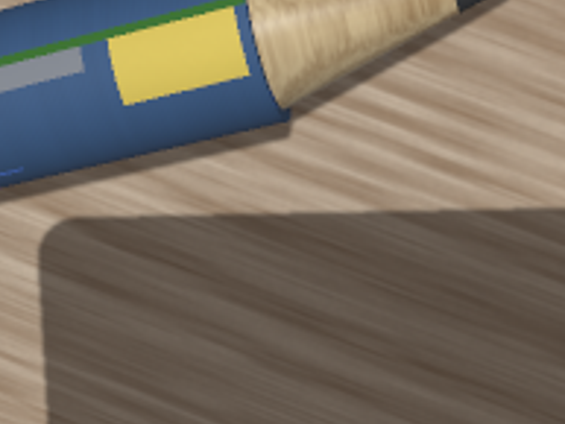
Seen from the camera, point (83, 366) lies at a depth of 17.2 cm.
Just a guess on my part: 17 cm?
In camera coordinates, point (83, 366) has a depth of 17.2 cm.
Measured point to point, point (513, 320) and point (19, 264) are 5.6 cm apart.
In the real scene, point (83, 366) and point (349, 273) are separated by 3.4 cm, point to point.
